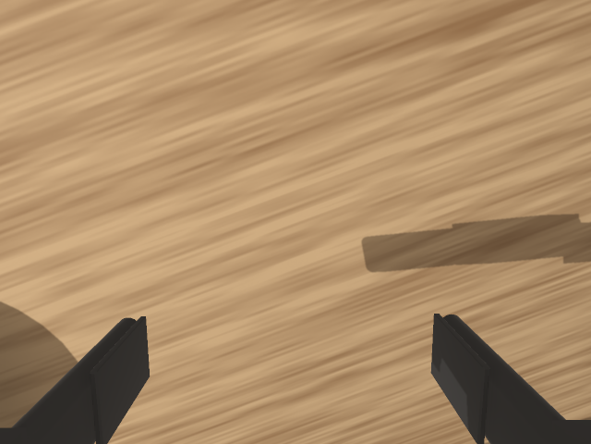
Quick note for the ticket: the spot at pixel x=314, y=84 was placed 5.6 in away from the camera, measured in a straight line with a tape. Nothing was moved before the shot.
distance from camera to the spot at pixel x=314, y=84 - 5.6 in.
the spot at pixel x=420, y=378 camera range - 7.7 in.
